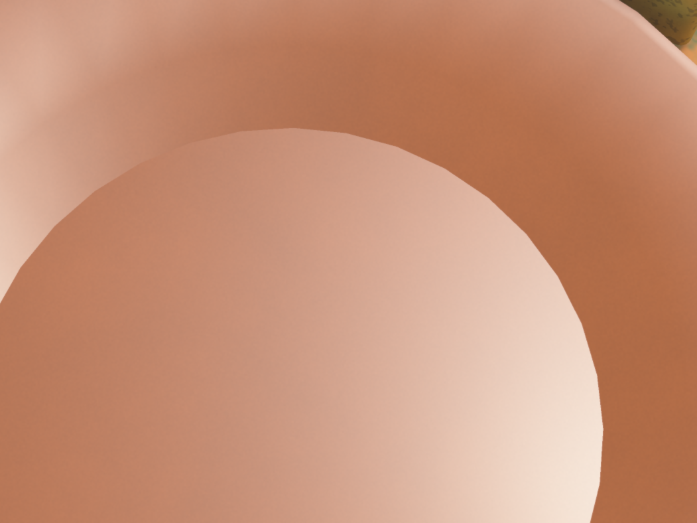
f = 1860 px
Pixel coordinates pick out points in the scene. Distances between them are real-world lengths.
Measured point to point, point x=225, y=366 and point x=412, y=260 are 50 mm apart.
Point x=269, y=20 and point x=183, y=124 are 32 mm apart.
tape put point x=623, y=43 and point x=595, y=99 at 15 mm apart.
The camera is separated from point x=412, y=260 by 449 mm.
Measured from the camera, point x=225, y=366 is 441 mm away.
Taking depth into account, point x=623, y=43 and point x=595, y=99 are 15 mm apart.
